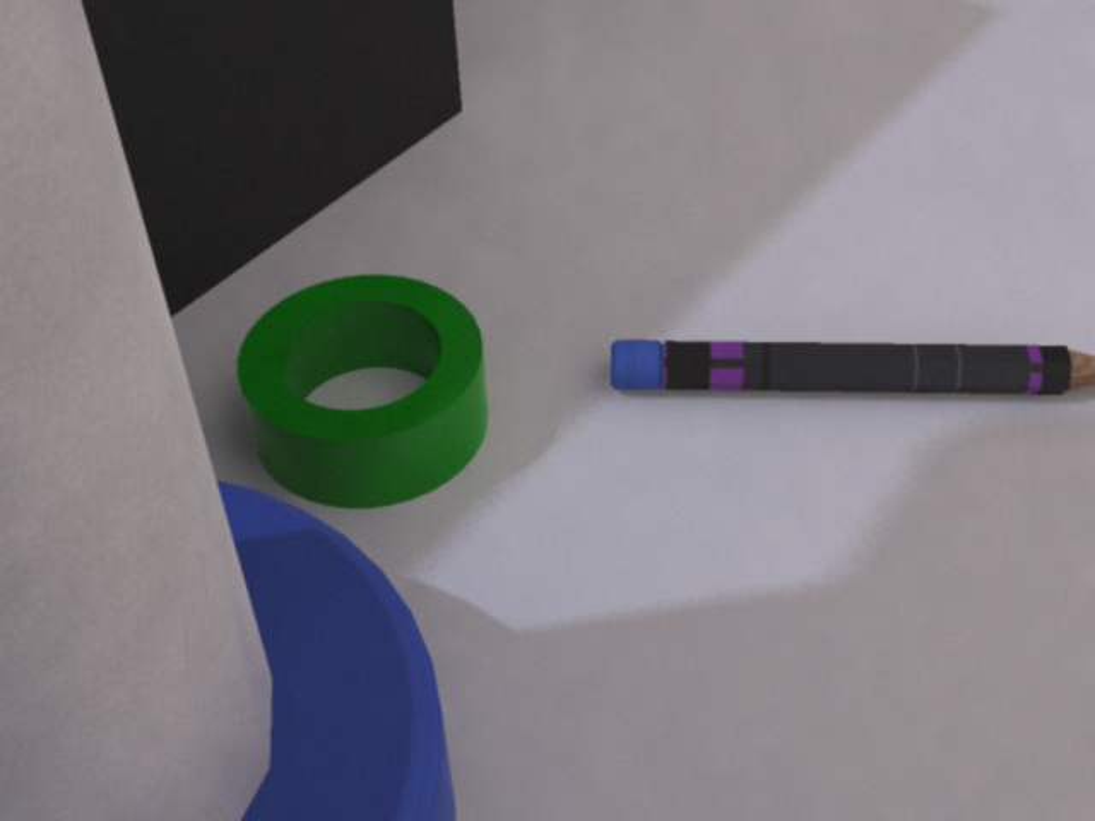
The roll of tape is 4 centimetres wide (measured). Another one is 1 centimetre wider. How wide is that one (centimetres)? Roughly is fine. 5
